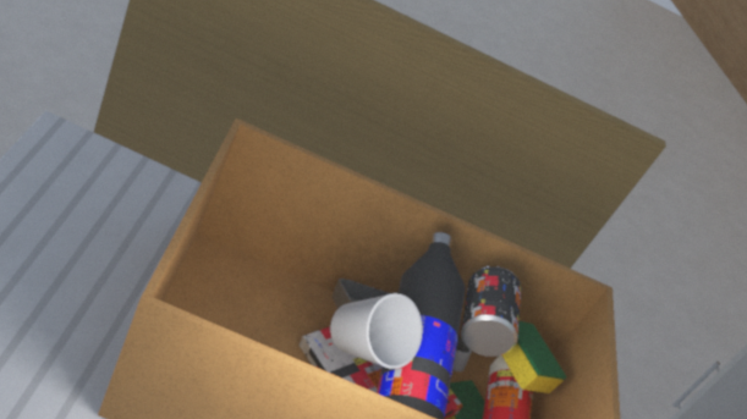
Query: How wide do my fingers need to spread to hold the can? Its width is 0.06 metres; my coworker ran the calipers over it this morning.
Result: 0.06 metres
